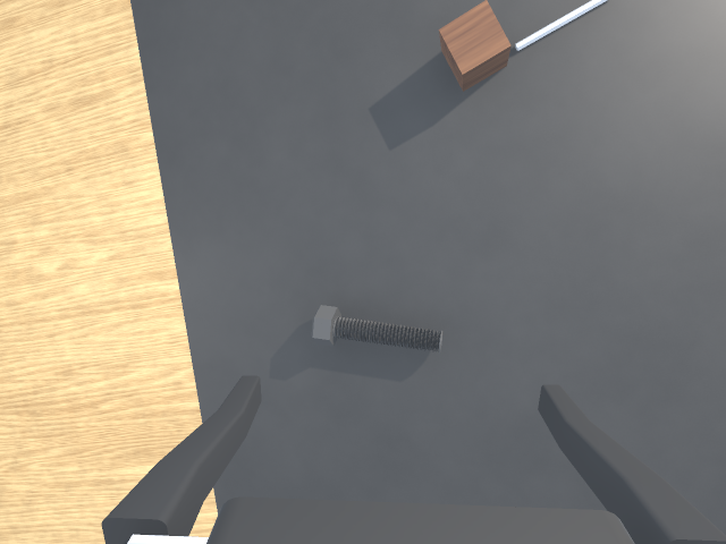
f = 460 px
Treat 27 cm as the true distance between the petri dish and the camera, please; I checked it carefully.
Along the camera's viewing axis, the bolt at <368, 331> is 32 cm out.
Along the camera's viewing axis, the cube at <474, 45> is 28 cm out.
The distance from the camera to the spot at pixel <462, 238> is 32 cm.
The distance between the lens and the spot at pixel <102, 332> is 148 cm.
